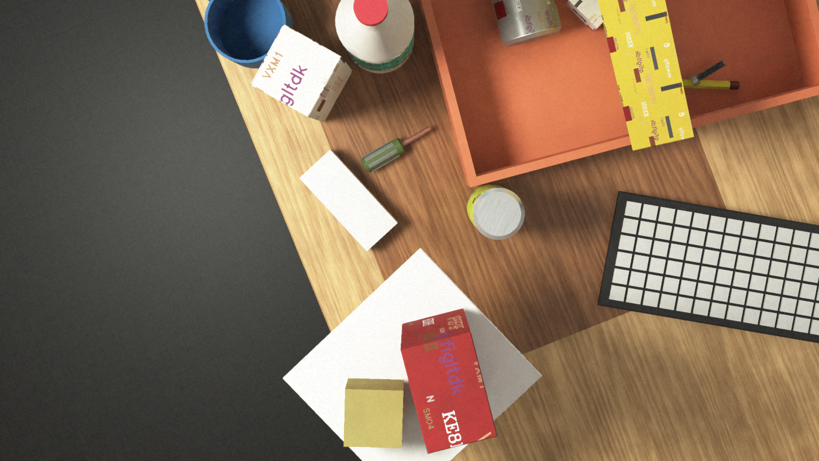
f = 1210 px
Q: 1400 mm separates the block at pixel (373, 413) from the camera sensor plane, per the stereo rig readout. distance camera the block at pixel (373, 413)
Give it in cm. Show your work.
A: Distance = 140.0 cm, as given
No estimate is needed, so the answer is 140.0 cm.
